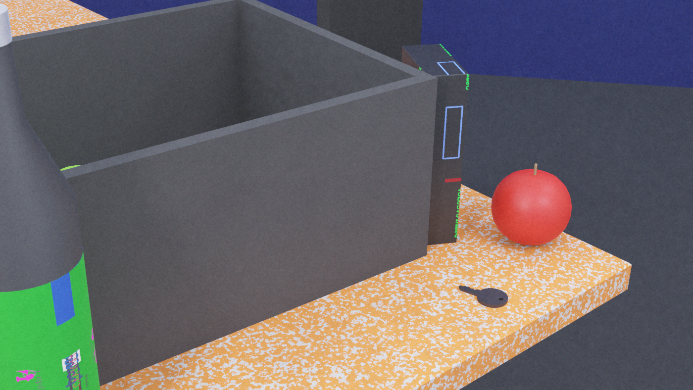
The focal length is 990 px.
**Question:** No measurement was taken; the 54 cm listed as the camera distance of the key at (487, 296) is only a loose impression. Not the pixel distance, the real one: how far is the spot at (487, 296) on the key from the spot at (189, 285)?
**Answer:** 25.3 cm

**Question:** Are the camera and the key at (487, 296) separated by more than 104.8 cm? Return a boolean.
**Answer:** false

